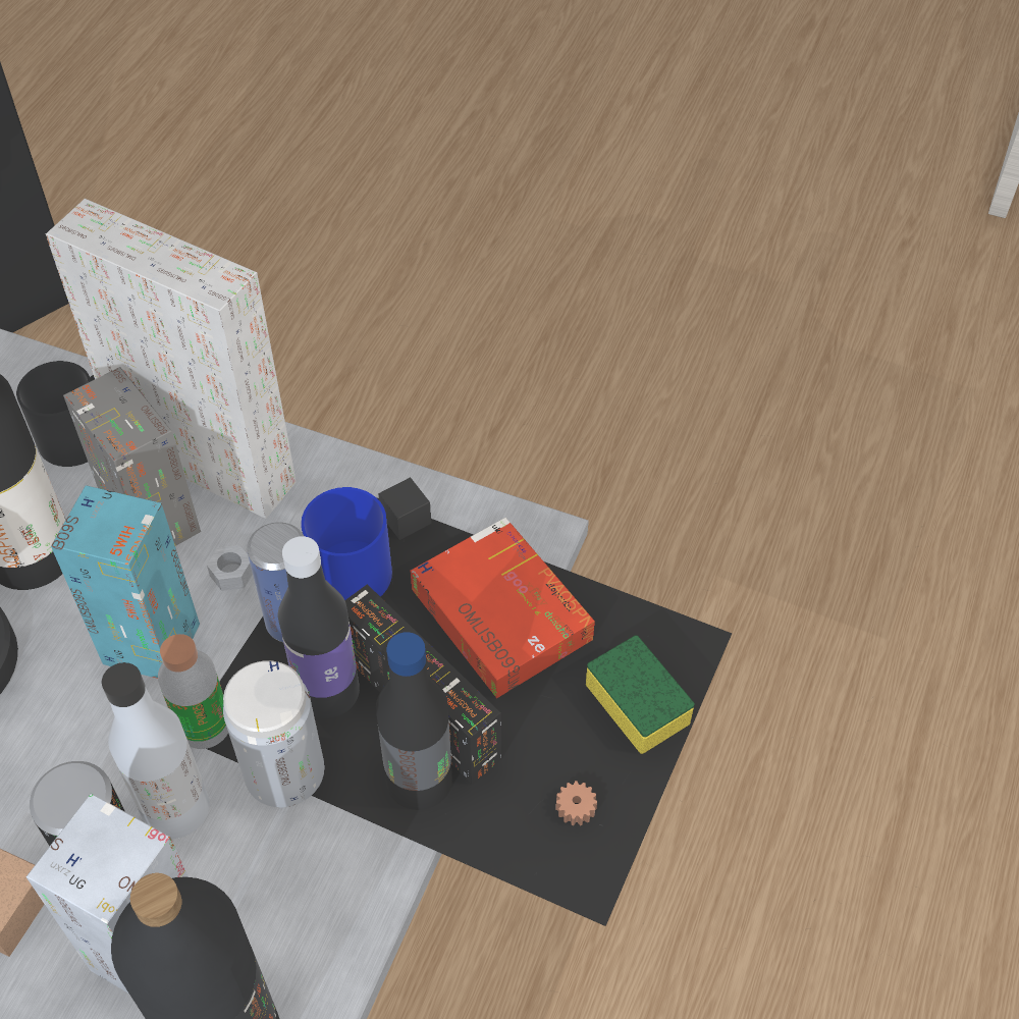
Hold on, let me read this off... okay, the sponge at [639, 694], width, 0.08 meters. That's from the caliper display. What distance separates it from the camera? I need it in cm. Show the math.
True span = 8.0 cm (your figure)
Edges: (610, 716), (667, 671)
Span in the image = sqrt((667 - 610)^2 + (716 - 671)^2) = 73 px
Focal length ≈ 1440 px
Depth = focal length * true span / span in the image = 1440 * 8.0 / 73 = 157.8 cm
